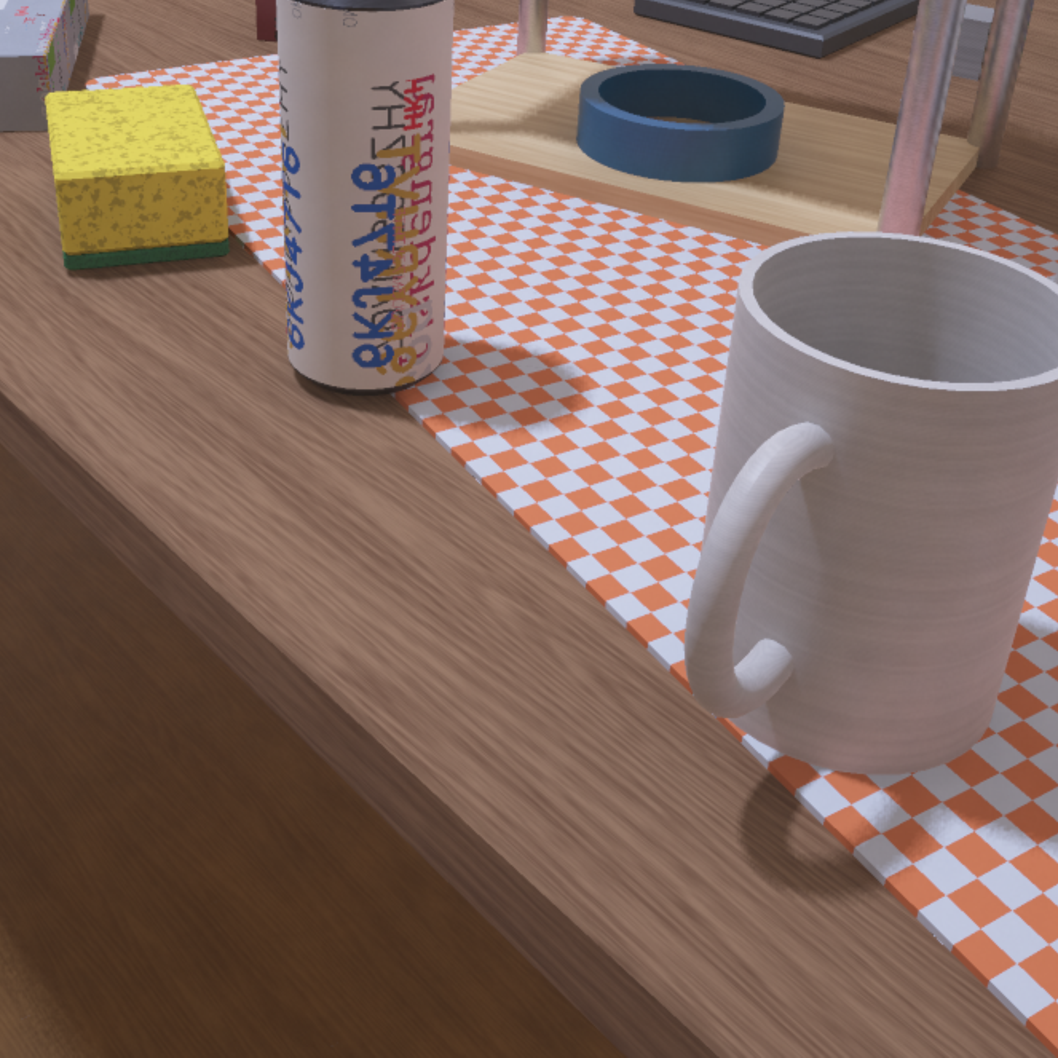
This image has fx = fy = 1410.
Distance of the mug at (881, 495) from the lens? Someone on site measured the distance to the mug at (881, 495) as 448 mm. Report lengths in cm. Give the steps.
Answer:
Depth ≈ 44.8 cm (given)
There's nothing to calculate: the depth is 44.8 cm.
